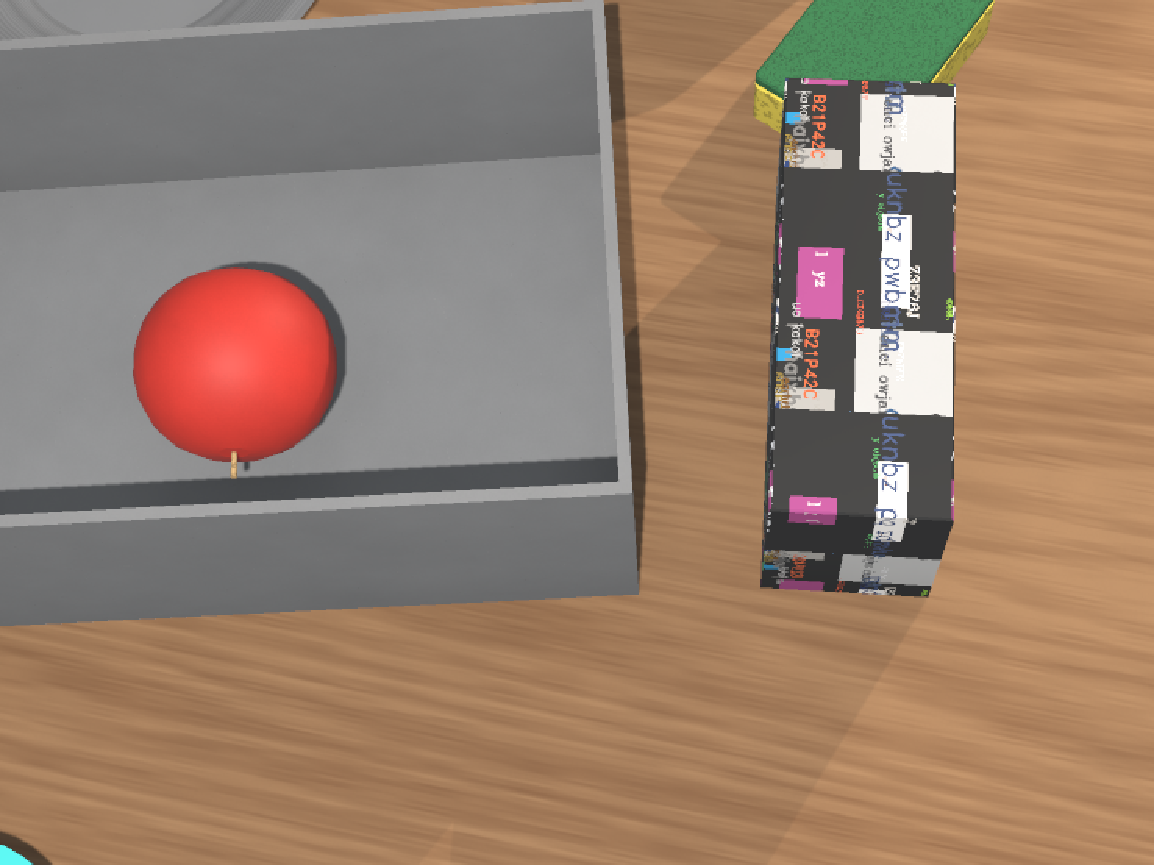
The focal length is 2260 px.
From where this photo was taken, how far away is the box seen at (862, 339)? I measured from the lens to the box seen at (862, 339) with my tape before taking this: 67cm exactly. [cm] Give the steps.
Depth = 67.0 cm (from the question)
There's nothing to calculate: the depth is 67.0 cm.
